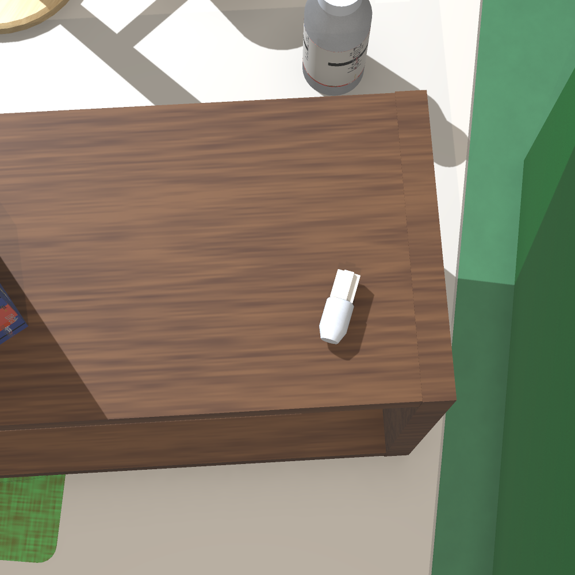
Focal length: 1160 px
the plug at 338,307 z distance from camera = 57 cm
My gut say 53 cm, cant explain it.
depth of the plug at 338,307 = 57 cm
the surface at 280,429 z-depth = 77 cm
